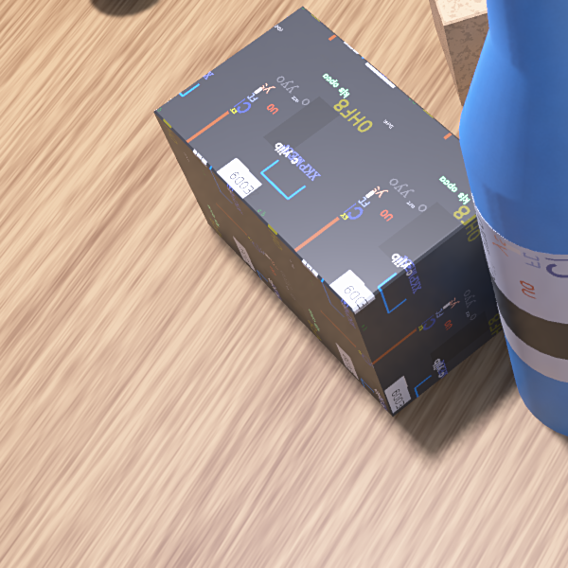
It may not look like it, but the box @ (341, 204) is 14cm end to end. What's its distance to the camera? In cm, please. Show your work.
Real size ≈ 14.0 cm, as given
Endpoints: (220, 63), (486, 341)
Apparent size = √((486 − 220)² + (341 − 63)²) = 385 px
Focal length ≈ 1500 px
Depth = focal length × real size / apparent size = 1500 × 14.0 / 385 = 54.5 cm
